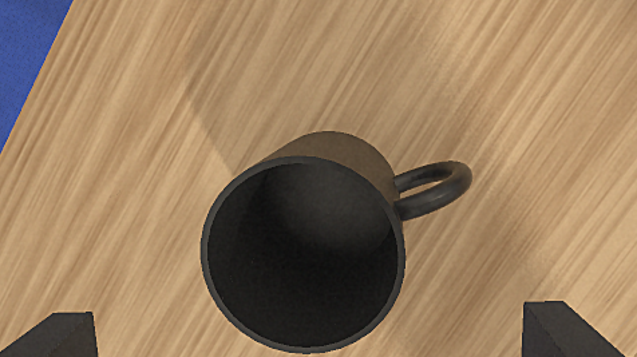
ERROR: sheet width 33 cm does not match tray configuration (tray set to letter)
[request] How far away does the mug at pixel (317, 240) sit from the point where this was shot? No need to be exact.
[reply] ~33 cm.
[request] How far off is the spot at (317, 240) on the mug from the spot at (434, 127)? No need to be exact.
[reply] ~9 cm.
